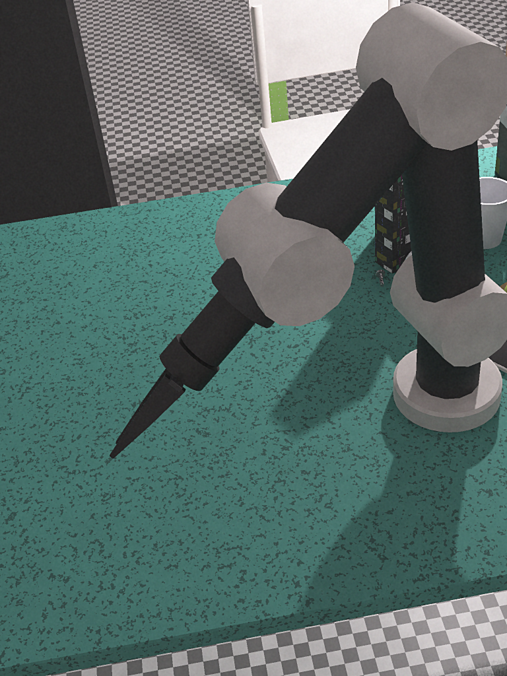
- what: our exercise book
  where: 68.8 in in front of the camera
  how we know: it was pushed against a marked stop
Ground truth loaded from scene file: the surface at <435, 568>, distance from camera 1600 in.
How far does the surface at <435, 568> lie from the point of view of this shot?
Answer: That 1600 in doesn't fit this picture. I'd estimate 41.4 in.
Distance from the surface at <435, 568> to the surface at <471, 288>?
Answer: 12.8 in
